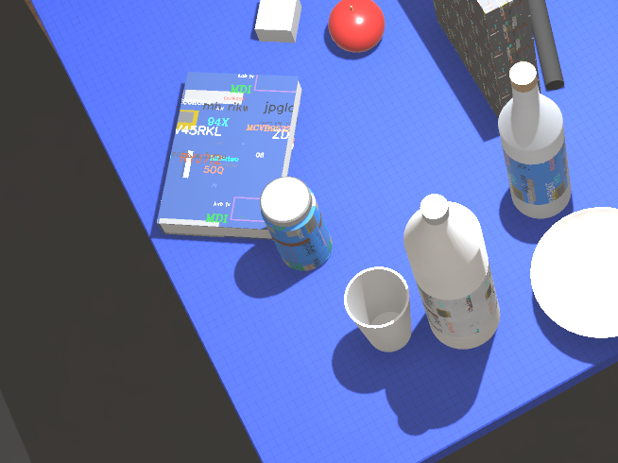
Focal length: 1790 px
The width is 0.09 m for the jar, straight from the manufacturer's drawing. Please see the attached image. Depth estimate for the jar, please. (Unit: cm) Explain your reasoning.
Actual span ≈ 9.0 cm (from the question)
Edge pixels: (271, 234), (320, 212)
Span in pixels = √((320 - 271)² + (234 - 212)²) = 54 px
Depth = focal length · actual span / span in pixels = 1790 · 9.0 / 54 = 298.3 cm
